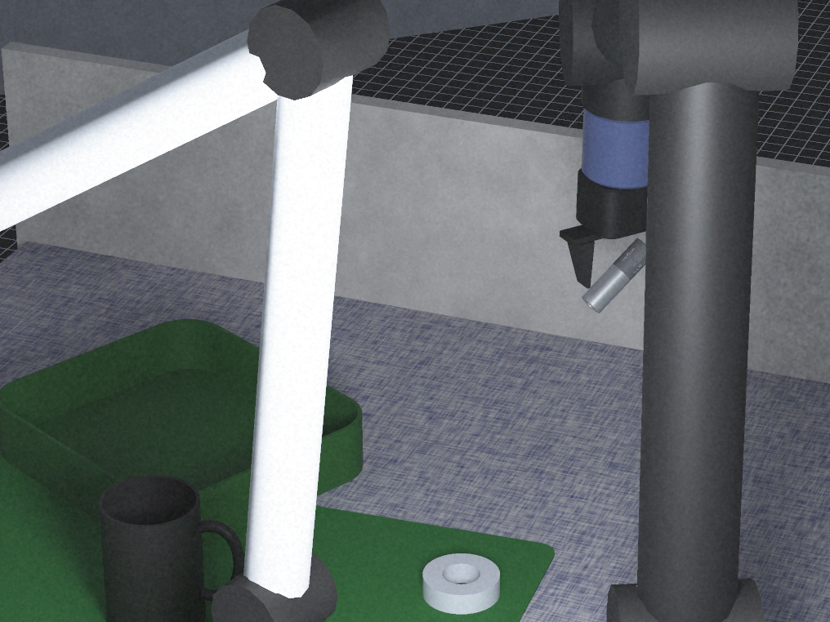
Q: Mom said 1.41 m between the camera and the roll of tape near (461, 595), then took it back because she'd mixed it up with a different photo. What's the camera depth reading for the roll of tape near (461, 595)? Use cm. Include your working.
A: Actual size ≈ 6.4 cm
Endpoints: (422, 584), (499, 584)
Size in pixels = 499 - 422 = 77 px
Focal length ≈ 2860 px
Depth = focal length * actual size / size in pixels = 2860 * 6.4 / 77 = 237.7 cm
